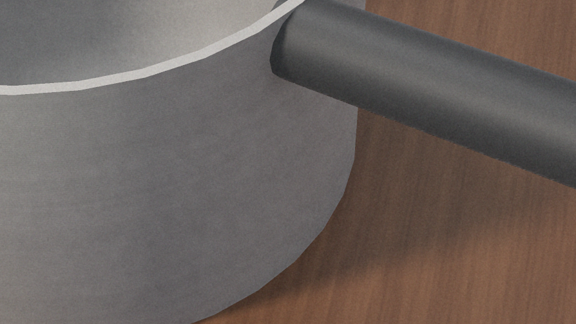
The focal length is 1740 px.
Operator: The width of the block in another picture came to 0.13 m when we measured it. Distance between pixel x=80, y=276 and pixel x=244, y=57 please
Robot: That's roughly 0.075 m.
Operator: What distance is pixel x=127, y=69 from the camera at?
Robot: 0.528 m from the camera.
